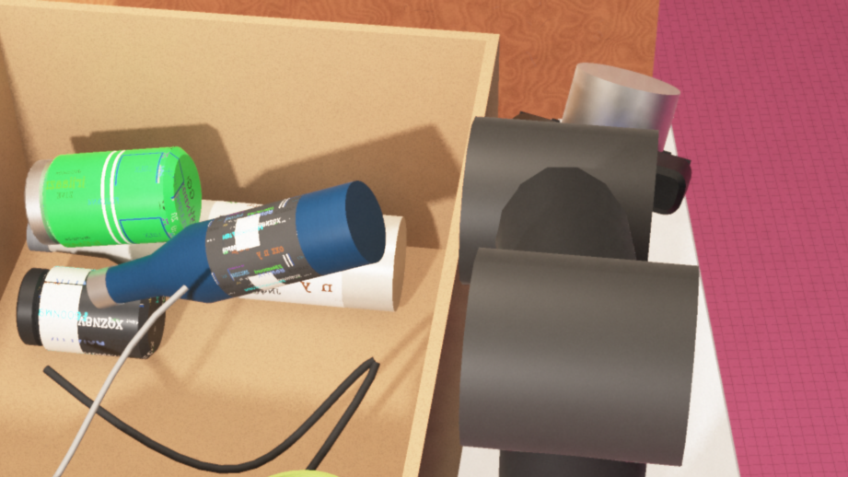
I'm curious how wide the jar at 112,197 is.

About 0.07 m.

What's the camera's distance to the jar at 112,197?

About 1.39 m.

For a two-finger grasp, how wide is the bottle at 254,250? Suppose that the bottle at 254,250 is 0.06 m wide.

0.06 m.

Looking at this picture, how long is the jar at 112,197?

About 0.14 m.

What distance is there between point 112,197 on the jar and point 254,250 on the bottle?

About 0.15 m.

